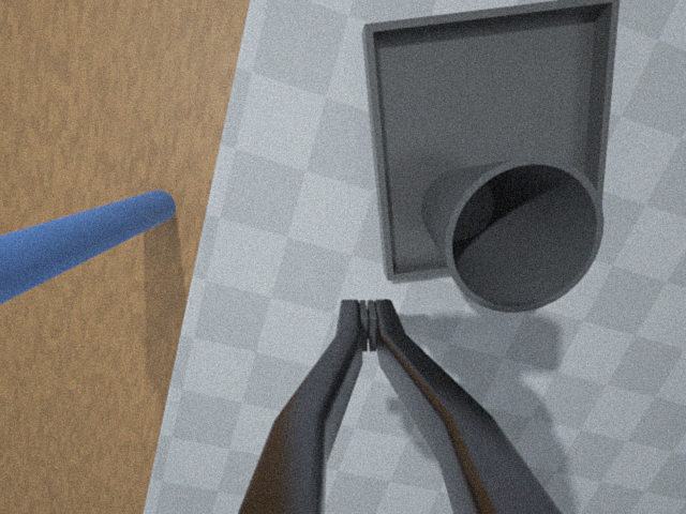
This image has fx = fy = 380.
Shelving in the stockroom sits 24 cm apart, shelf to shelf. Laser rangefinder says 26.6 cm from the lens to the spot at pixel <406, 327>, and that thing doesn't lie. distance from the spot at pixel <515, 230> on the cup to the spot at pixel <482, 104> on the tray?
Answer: around 7.7 cm
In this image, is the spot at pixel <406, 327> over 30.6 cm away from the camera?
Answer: no
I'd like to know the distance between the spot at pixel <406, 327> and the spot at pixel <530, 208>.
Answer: around 11.4 cm
